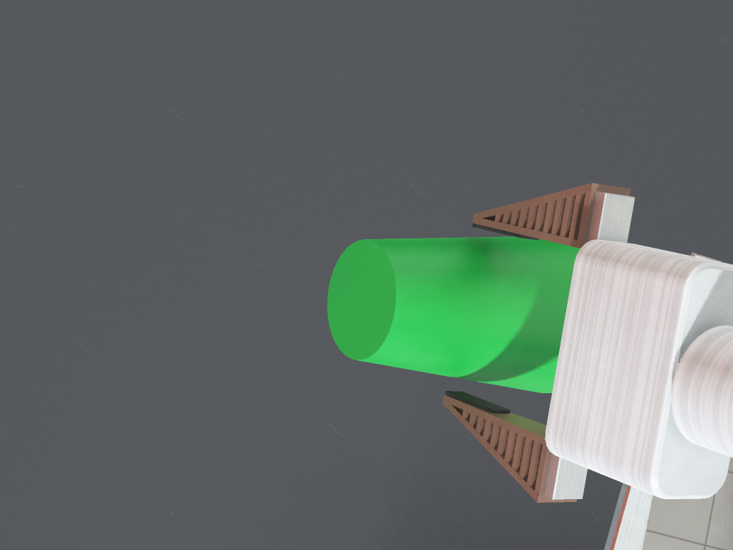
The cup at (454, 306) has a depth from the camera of 61 cm.
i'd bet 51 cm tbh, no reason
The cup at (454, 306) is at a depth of 61 cm.
